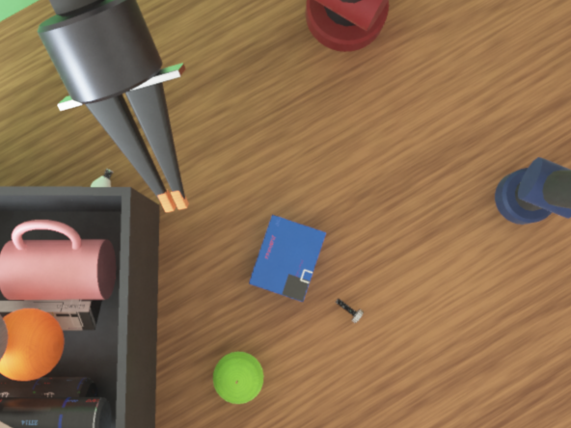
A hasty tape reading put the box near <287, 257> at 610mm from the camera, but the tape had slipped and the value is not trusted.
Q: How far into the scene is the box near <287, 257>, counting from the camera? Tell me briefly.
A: The depth of the box near <287, 257> is 796mm.
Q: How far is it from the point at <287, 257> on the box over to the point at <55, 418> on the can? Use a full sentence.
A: The segment joining the point at <287, 257> on the box and the point at <55, 418> on the can has a length of 324mm.
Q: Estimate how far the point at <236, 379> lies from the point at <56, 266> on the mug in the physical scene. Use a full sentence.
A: The vector from the point at <56, 266> on the mug to the point at <236, 379> has a length of 247mm.
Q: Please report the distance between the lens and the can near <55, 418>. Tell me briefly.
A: The camera is separated from the can near <55, 418> by 667mm.
